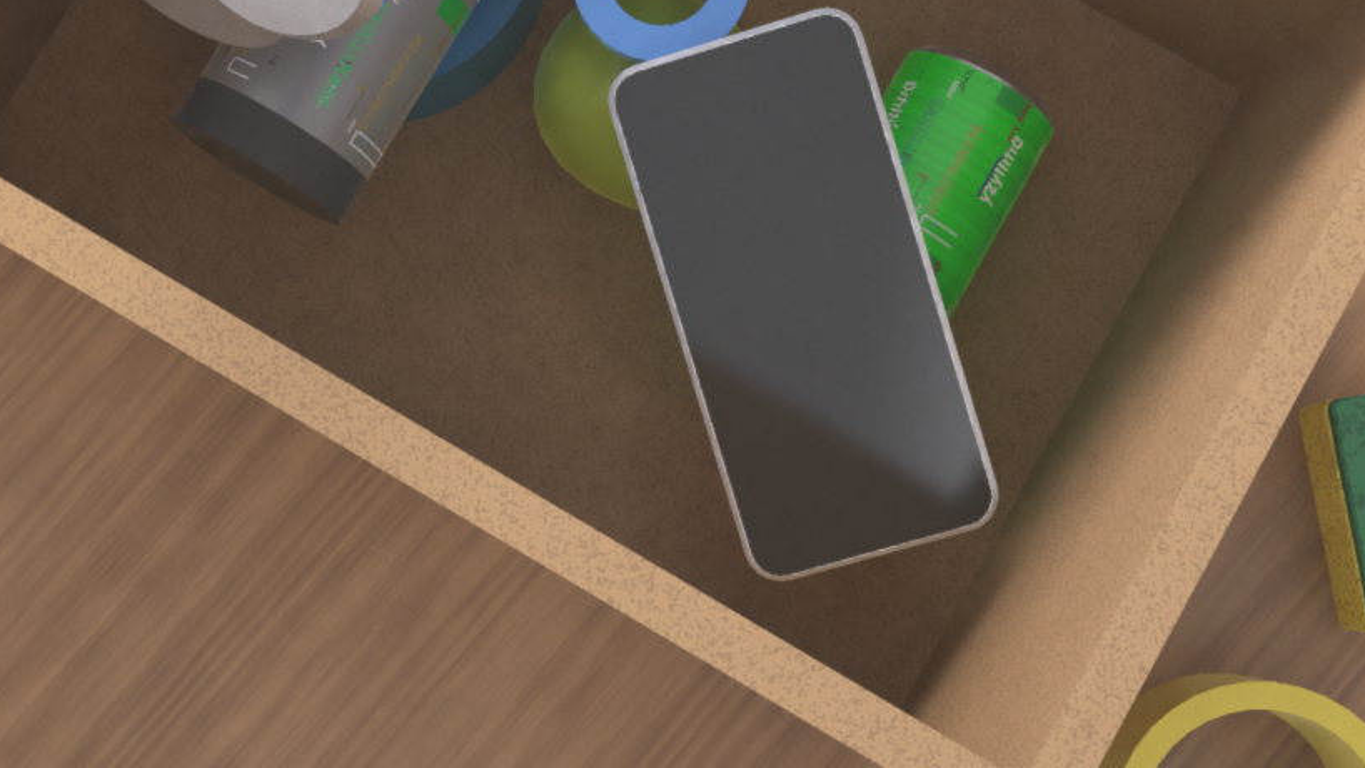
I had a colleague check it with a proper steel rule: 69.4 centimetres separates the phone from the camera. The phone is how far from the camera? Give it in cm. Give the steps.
Distance ~ 69.4 cm (as stated)
No estimate is needed, so the answer is 69.4 cm.
